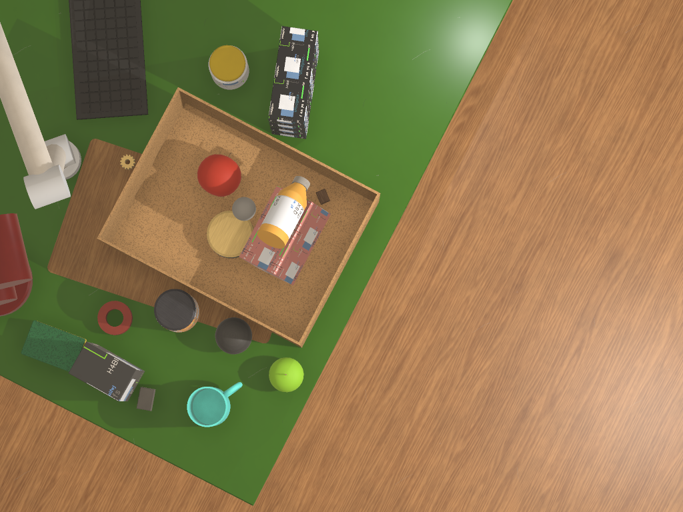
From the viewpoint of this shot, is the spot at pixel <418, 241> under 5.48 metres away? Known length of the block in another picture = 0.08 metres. Yep.
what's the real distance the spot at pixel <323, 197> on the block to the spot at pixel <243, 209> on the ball 0.15 metres.
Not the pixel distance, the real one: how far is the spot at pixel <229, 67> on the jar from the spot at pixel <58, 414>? 1.06 metres.
